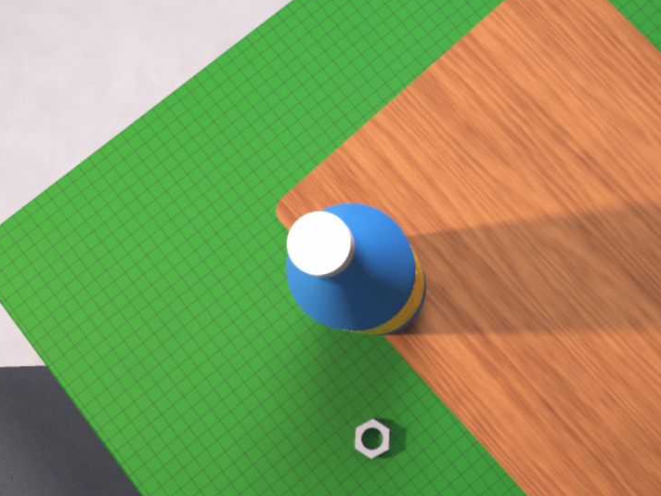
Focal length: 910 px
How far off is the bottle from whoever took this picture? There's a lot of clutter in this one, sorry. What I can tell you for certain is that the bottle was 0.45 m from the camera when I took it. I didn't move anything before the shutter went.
0.45 m
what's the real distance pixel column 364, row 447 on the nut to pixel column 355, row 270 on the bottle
0.255 m
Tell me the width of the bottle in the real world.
0.078 m
